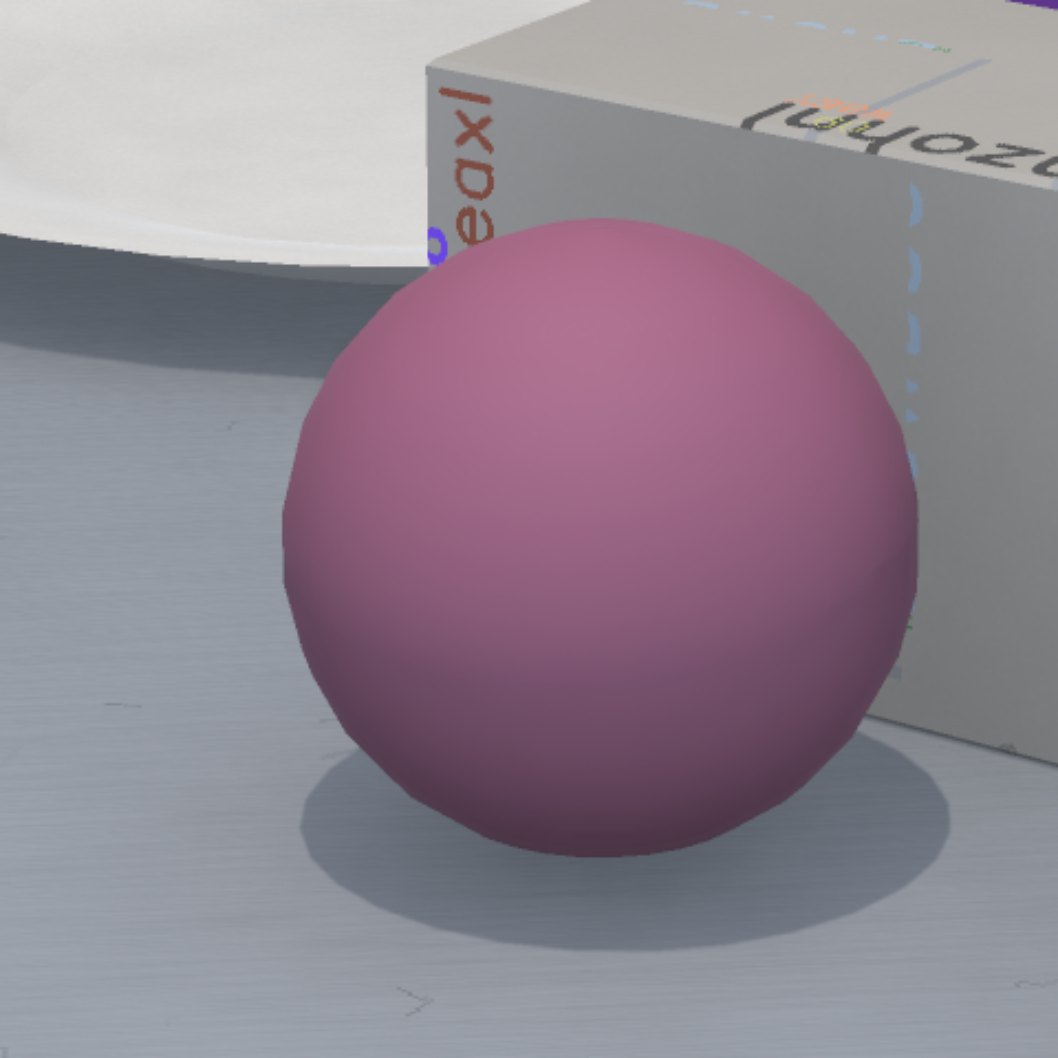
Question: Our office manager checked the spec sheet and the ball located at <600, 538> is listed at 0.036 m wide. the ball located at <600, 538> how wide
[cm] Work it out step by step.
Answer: Actual span = 3.6 cm (given)
There's nothing to calculate: the width is 3.6 cm.
